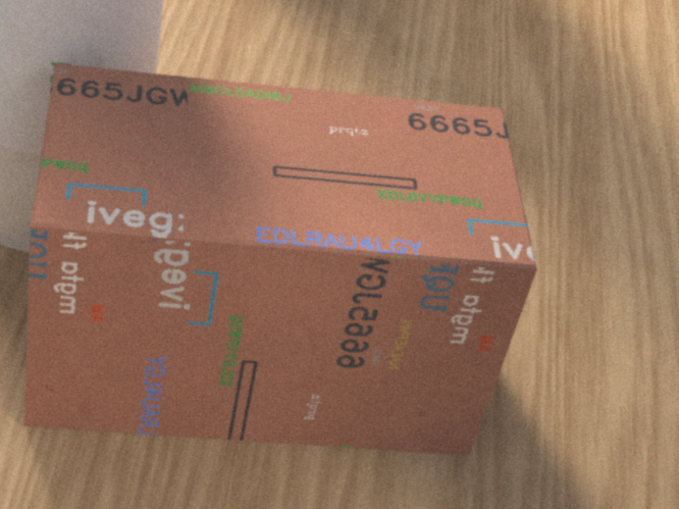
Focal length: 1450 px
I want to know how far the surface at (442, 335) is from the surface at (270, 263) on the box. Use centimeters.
roughly 5.2 centimeters

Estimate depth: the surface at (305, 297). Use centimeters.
The surface at (305, 297) sits about 36.6 centimeters away.

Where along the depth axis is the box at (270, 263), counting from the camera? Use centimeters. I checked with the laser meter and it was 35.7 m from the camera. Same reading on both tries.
That 35.7 m doesn't fit this picture. I'd estimate 35.7 centimeters.

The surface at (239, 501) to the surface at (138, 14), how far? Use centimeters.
I'd say 13.6 centimeters.

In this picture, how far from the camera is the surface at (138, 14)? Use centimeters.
I'd estimate 39.9 centimeters.

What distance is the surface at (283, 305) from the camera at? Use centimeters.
Close to 36.8 centimeters.

